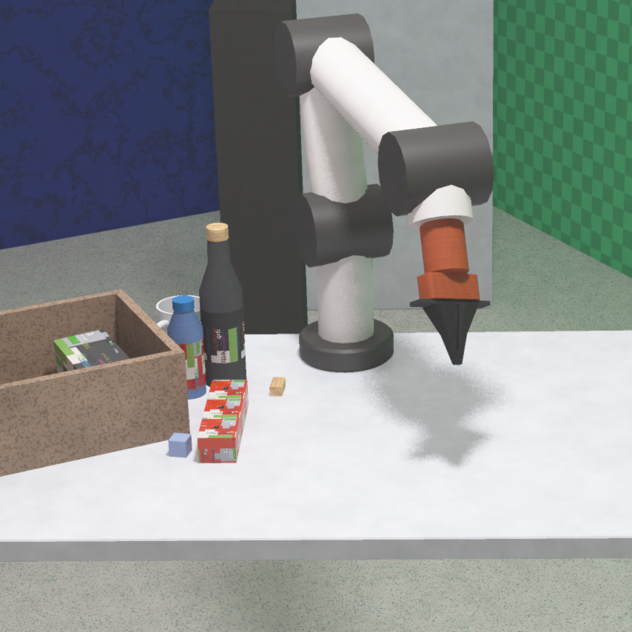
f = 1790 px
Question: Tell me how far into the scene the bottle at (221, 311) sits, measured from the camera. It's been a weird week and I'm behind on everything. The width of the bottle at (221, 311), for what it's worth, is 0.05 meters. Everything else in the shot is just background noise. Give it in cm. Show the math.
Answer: True span = 5.0 cm (your figure)
Endpoints: (200, 305), (242, 303)
Apparent span = sqrt((242 - 200)^2 + (305 - 303)^2) = 42 px
Depth = focal length * true span / apparent span = 1790 * 5.0 / 42 = 213.1 cm
